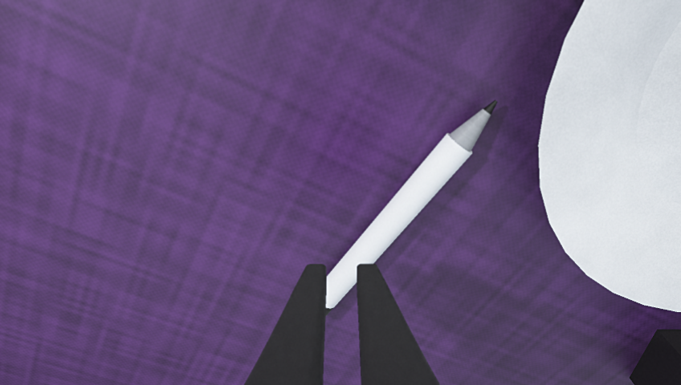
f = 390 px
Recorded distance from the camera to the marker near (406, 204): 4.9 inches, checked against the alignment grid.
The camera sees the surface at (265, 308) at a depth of 6.3 inches.
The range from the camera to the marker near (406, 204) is 4.9 inches.
